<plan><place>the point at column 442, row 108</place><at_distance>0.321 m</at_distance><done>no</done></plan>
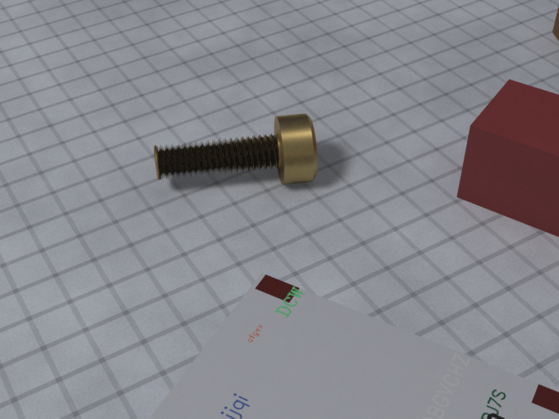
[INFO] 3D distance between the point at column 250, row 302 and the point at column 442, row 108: 0.176 m.
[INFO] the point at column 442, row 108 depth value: 0.408 m.
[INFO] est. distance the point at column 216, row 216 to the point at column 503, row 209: 0.122 m.
